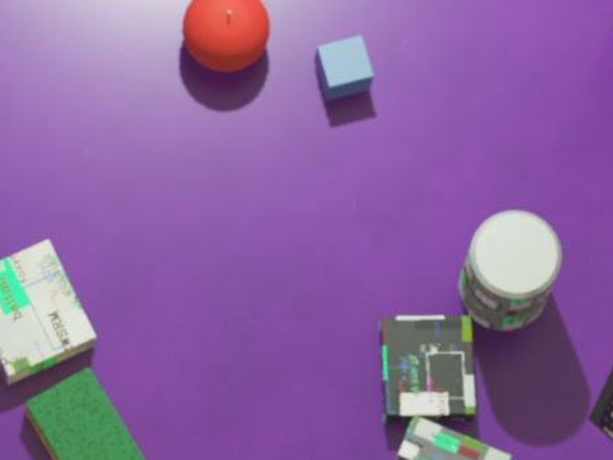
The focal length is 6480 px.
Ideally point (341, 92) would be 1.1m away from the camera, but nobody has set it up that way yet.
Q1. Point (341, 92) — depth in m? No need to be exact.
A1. 5.4

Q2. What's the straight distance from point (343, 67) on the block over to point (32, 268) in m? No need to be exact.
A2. 0.3

